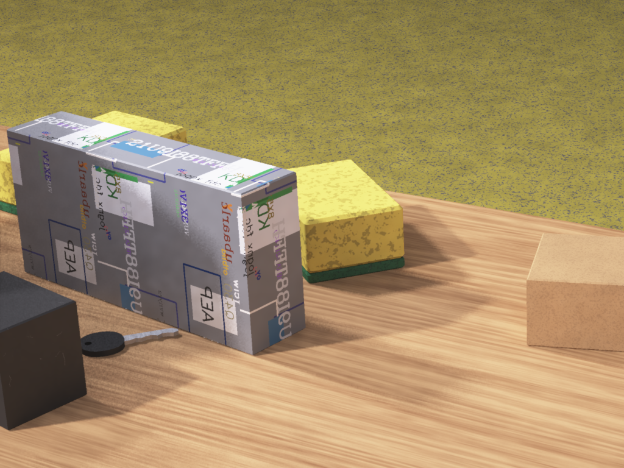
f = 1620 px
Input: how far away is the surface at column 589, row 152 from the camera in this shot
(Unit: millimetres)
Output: 2901 millimetres
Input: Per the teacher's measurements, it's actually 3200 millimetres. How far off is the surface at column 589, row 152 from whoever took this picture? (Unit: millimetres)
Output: 3200 millimetres
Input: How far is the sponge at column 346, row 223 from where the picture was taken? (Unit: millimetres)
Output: 1011 millimetres
